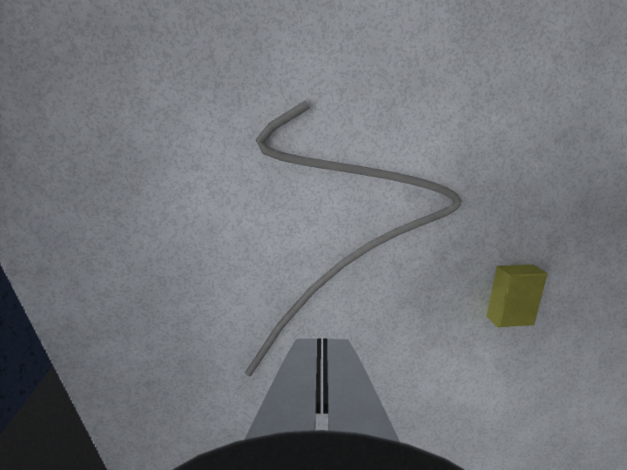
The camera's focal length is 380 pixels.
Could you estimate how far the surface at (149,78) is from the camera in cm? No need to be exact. 18 centimeters
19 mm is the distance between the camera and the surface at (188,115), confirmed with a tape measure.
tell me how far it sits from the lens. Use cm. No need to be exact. It looks closer to 19 centimeters, so I'd double-check that 19 mm.
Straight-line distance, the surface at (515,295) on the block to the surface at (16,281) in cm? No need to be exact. 29 centimeters
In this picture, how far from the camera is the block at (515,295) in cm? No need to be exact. 24 centimeters
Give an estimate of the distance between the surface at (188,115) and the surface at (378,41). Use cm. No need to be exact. 10 centimeters
